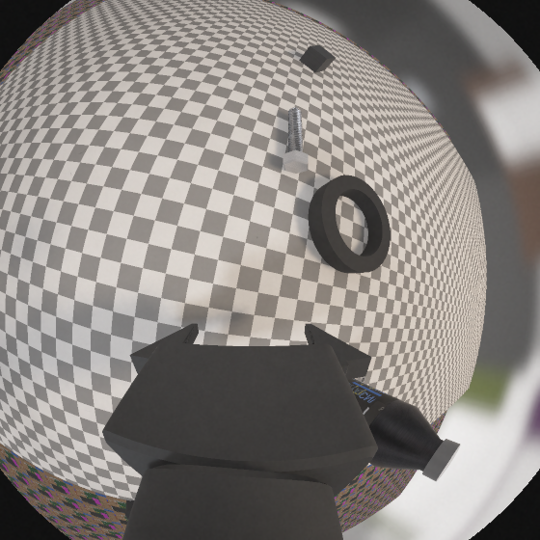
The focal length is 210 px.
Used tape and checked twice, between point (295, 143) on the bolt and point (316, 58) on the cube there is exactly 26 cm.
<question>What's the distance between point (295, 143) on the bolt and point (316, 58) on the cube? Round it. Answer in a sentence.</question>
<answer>The Euclidean distance from point (295, 143) on the bolt to point (316, 58) on the cube measures 26 cm.</answer>
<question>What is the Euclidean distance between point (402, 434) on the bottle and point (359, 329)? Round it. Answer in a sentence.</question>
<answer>As the crow flies, point (402, 434) on the bottle to point (359, 329) is 17 cm.</answer>
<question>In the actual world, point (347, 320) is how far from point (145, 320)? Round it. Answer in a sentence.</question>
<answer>The 3D distance between point (347, 320) and point (145, 320) comes to 24 cm.</answer>
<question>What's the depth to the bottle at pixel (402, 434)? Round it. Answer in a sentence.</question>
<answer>The distance between the lens and the bottle at pixel (402, 434) is 10 cm.</answer>
